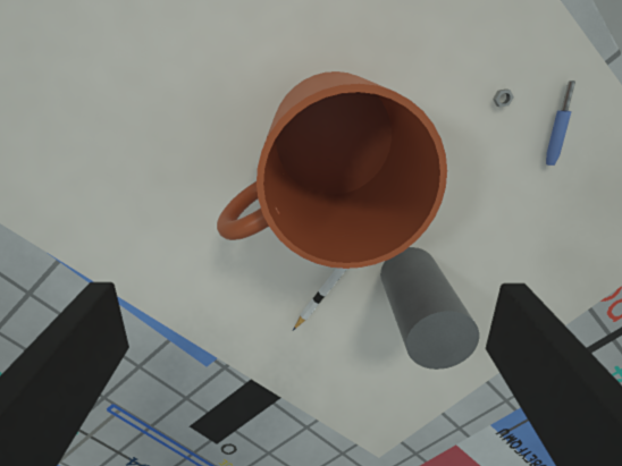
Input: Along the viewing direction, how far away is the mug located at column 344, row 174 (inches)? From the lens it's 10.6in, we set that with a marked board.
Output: 10.6in
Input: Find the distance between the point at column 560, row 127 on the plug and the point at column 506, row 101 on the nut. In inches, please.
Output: around 1.5in
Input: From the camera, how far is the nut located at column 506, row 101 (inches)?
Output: around 10in
